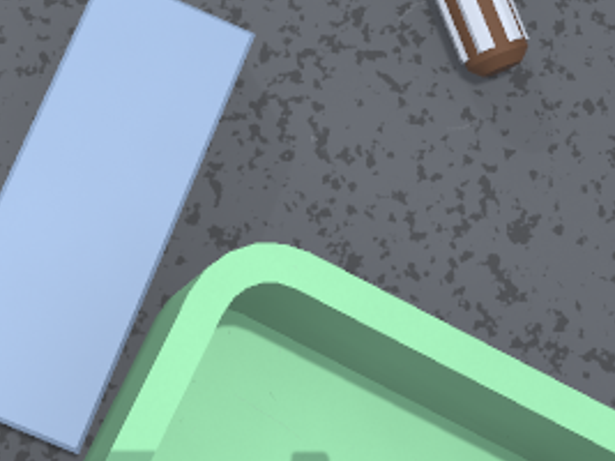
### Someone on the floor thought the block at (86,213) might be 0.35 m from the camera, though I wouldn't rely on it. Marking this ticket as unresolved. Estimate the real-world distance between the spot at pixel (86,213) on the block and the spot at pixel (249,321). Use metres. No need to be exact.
I get 0.05 m.

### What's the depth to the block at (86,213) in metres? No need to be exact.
Depth: 0.29 m.

